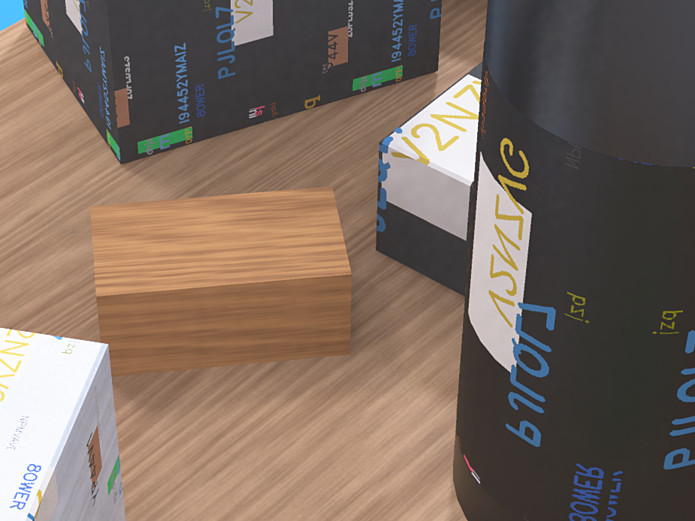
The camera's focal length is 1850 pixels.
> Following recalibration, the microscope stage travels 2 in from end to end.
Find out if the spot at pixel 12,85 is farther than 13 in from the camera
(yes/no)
yes
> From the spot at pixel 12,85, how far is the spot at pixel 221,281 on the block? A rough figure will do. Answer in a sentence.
That's roughly 5 in.
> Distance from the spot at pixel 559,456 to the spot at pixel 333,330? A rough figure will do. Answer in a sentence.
My estimate is 3 in.
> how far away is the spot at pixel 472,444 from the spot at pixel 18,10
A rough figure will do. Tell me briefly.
Approximately 67 in.
